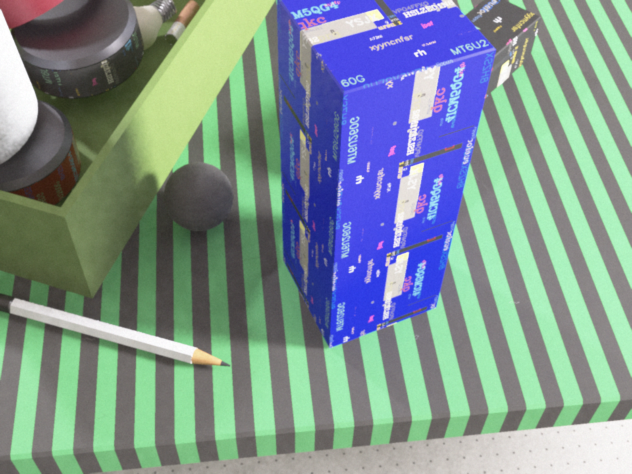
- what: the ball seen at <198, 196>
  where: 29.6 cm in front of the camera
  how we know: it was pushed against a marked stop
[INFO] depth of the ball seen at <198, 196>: 29.6 cm
